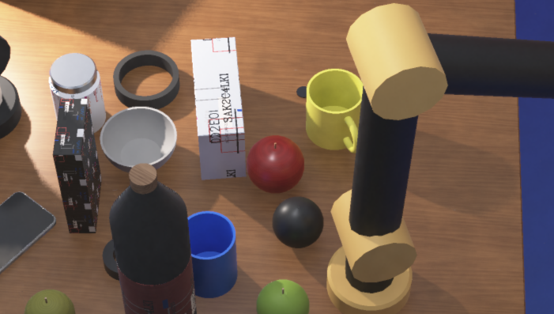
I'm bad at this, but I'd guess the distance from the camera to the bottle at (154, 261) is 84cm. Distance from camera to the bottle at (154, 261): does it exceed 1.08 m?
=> Yep.
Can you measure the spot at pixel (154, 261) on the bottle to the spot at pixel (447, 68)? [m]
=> 0.4
